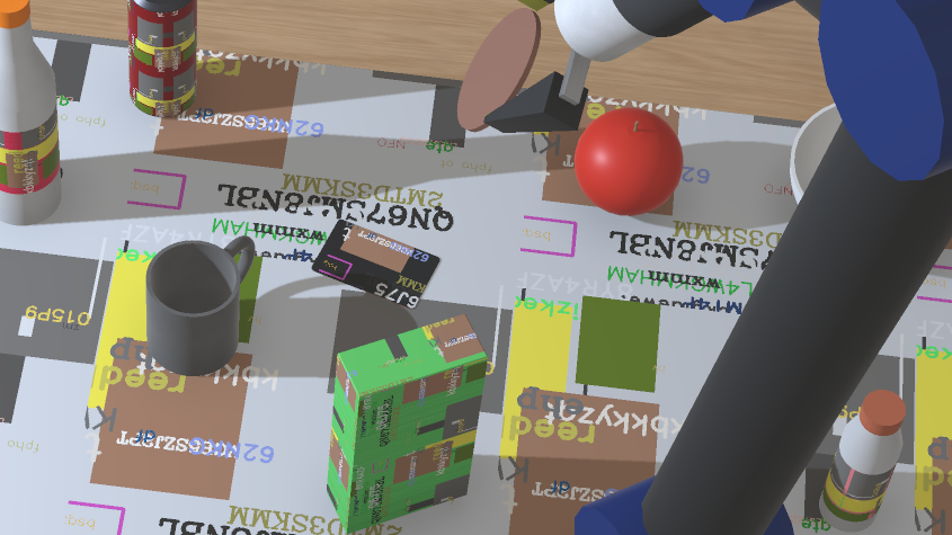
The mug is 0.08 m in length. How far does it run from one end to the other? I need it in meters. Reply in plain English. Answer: Along its longest axis, the mug measures 0.08 m.
